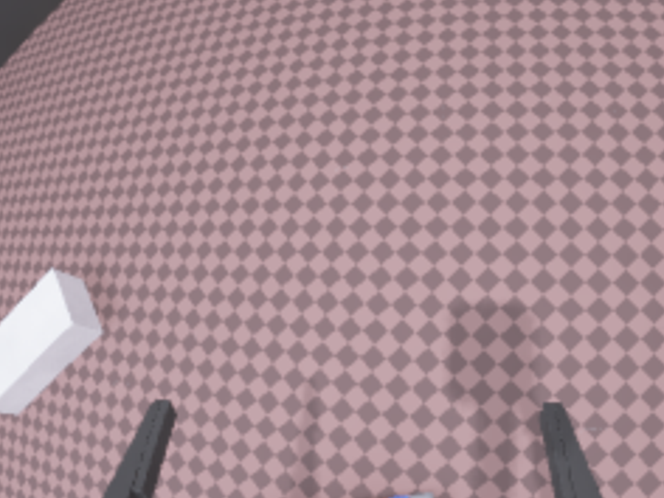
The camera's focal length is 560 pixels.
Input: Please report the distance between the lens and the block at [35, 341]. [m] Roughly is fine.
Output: 0.29 m
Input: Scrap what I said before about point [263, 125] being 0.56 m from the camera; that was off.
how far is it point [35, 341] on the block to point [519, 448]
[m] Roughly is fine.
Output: 0.27 m
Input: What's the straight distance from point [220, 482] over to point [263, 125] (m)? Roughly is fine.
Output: 0.19 m
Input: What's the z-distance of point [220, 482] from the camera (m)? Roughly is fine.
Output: 0.26 m
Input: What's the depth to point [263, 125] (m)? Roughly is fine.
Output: 0.31 m
